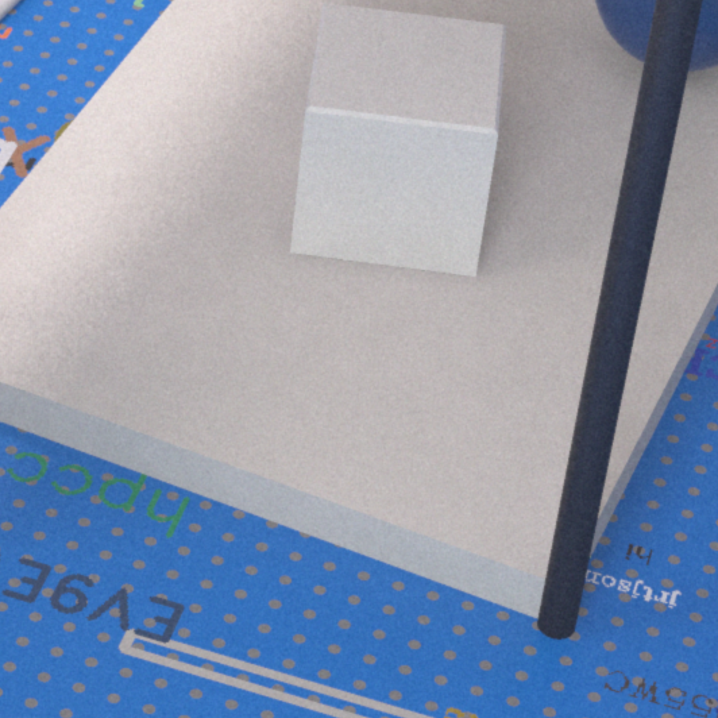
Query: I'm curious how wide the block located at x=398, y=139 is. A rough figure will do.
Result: 6 centimetres
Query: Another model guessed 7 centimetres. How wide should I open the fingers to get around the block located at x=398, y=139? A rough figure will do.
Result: 6 centimetres
